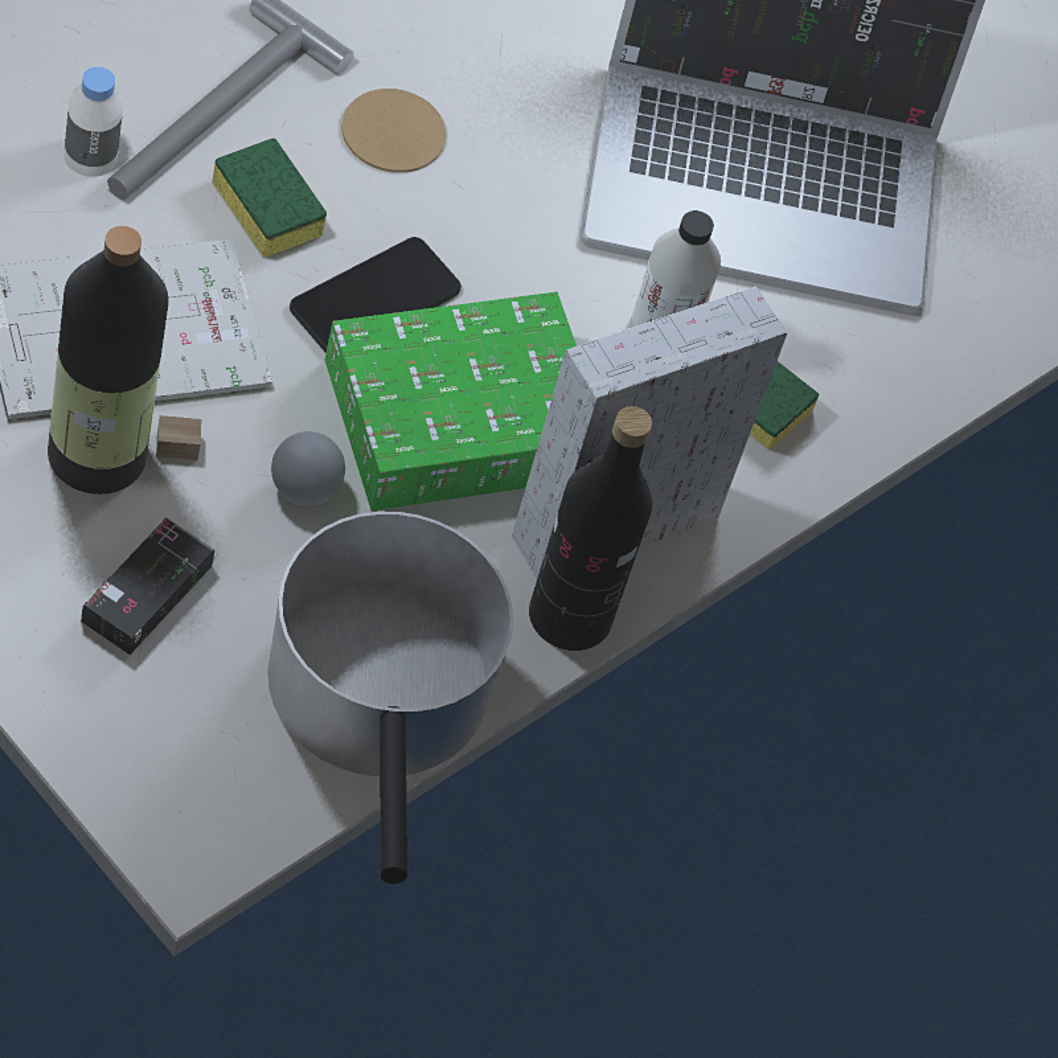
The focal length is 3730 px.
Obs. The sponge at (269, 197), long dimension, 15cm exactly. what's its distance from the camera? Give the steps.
Real size = 15.0 cm, as given
Endpoints: (237, 151), (300, 242)
Apparent size = √((300 − 237)² + (242 − 151)²) = 111 px
Distance from the camera = focal length × real size / apparent size = 3730 × 15.0 / 111 = 504.1 cm
